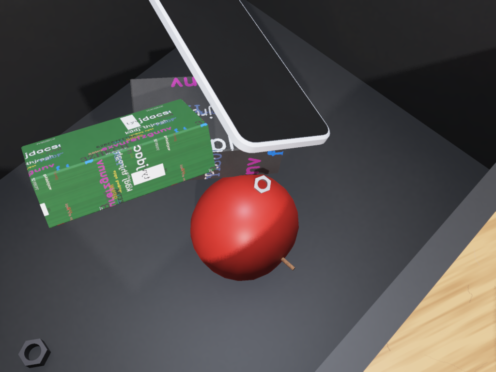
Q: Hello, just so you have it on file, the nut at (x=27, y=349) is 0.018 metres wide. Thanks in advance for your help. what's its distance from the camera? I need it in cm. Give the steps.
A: Actual span ≈ 1.8 cm (from the question)
Edges: (22, 346), (46, 359)
Span in the image = √((46 - 22)² + (359 - 346)²) = 27 px
Focal length ≈ 560 px
Depth = focal length · actual span / span in the image = 560 · 1.8 / 27 = 37.3 cm
